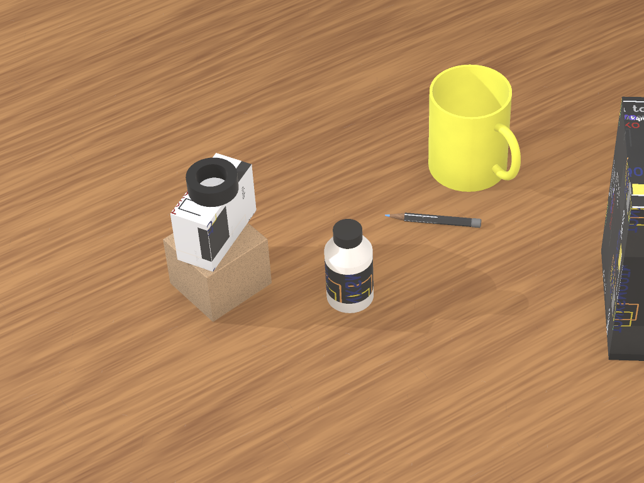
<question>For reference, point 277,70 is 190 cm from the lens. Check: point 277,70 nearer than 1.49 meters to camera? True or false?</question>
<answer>False.</answer>
